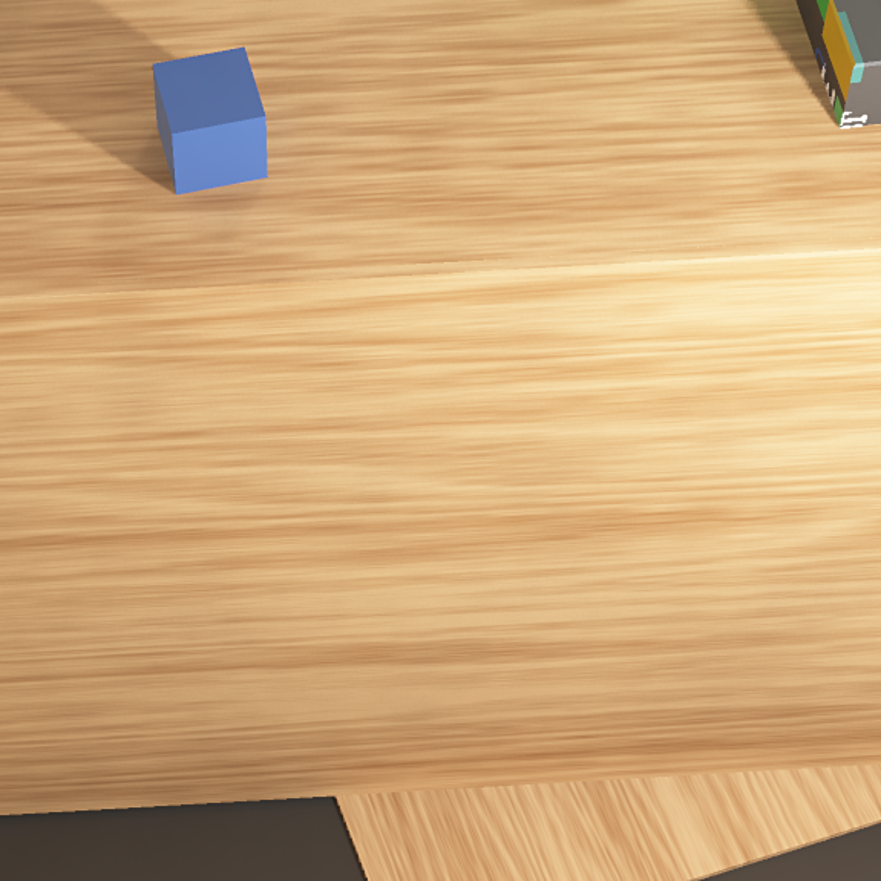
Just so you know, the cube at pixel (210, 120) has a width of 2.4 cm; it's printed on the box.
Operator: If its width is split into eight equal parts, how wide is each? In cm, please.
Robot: 0.3
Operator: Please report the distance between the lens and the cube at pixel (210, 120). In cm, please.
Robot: 63.6
